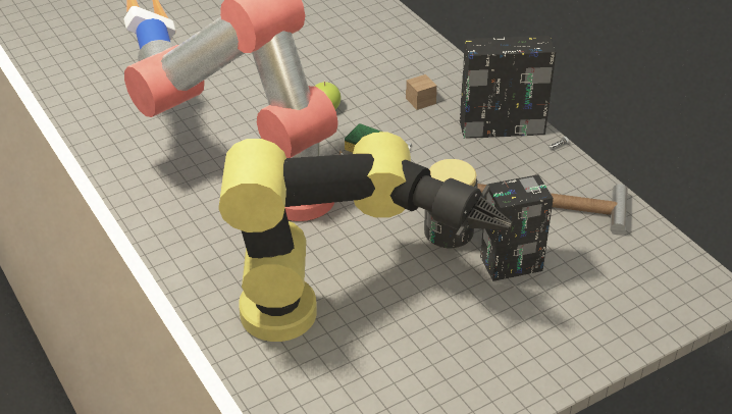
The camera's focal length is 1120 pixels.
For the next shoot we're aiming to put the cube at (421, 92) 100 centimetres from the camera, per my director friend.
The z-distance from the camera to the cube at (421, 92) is 222 centimetres.
